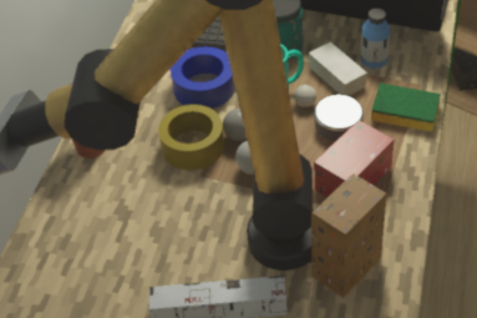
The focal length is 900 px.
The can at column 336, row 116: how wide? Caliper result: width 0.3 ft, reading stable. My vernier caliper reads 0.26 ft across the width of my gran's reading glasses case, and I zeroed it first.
0.3 ft
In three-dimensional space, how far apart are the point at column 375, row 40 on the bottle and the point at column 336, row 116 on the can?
0.6 ft
